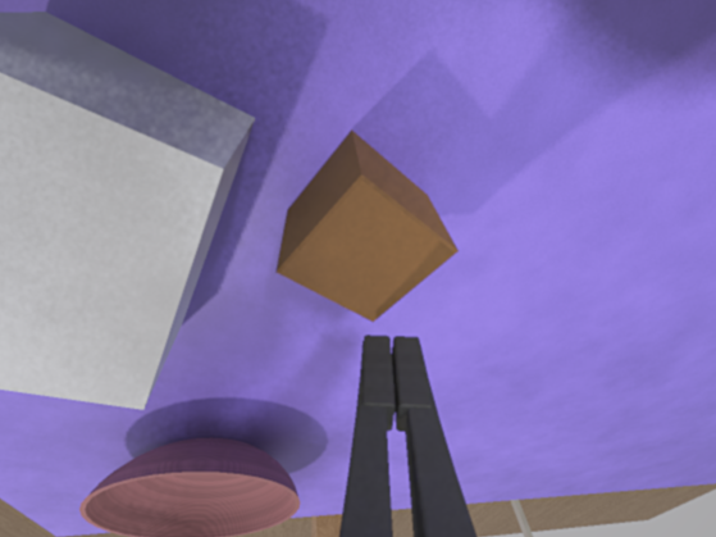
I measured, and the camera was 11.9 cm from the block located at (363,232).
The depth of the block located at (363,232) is 11.9 cm.
